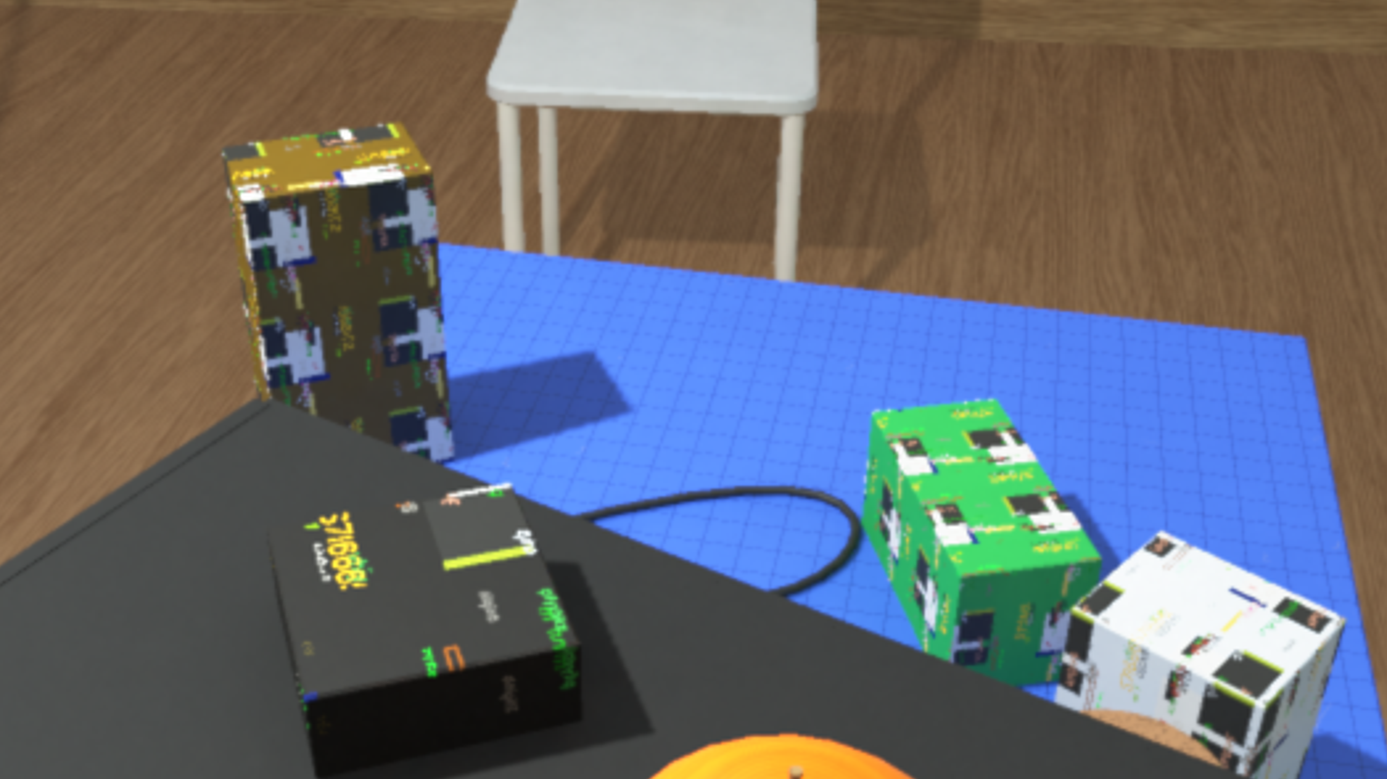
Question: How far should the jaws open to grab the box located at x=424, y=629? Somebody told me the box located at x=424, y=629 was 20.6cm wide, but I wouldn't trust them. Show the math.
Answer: Depth: about 43.7 cm
Edge pixels: (288, 654), (559, 595)
Span in the image = sqrt((559 - 288)^2 + (654 - 595)^2) = 277 px
Focal length: about 1730 px
Physical span = depth * span in the image / focal length = 43.7 * 277 / 1730 = 7.0 cm
